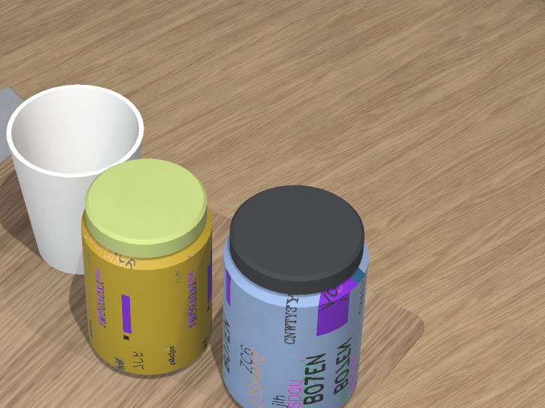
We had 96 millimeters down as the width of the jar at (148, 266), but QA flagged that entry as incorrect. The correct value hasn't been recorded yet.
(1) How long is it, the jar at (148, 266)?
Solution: 134 millimeters.
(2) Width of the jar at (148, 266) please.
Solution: 76 millimeters.
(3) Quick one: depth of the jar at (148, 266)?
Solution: 1071 millimeters.
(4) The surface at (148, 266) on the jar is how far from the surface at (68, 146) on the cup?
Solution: 168 millimeters.
